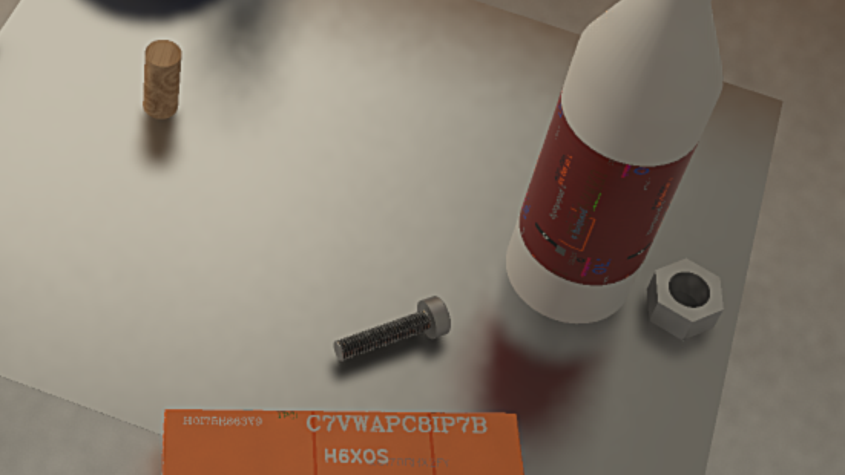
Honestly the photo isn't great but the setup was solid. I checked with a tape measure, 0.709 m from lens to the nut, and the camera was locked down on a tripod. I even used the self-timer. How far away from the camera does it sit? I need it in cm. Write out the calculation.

Depth = 70.9 cm (given)
No estimate is needed, so the answer is 70.9 cm.
